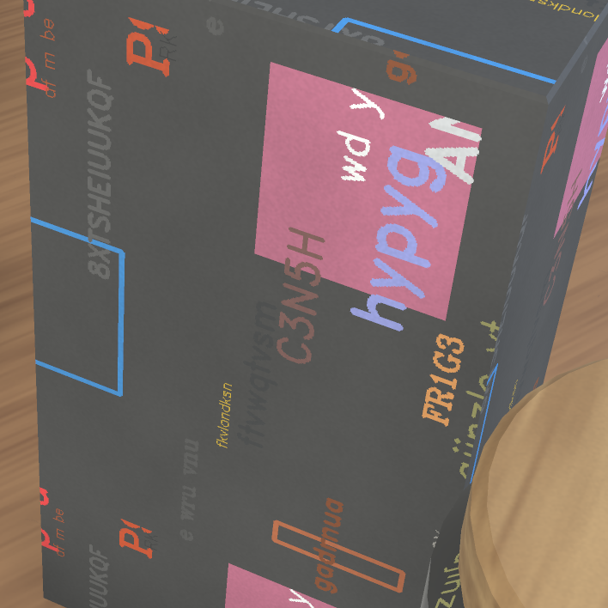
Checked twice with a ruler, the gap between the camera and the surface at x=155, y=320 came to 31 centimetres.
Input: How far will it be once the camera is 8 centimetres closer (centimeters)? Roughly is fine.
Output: Going by the figure you gave, it's 23 centimetres.
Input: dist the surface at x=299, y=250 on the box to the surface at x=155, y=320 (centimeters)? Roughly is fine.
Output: It comes to 4 centimetres.
